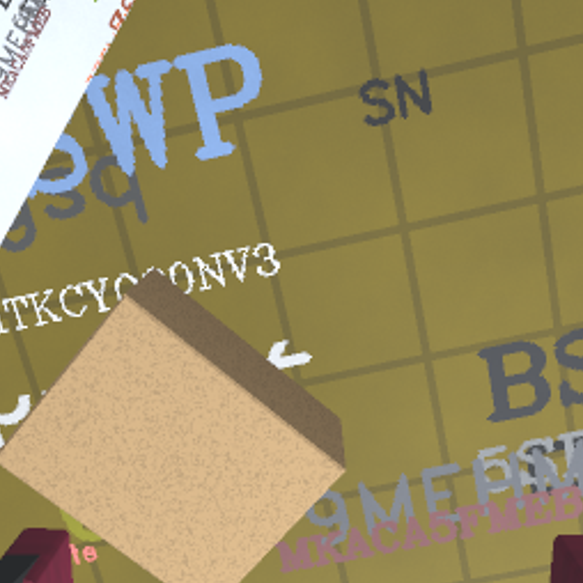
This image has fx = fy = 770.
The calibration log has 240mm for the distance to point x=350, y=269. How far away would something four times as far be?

960mm

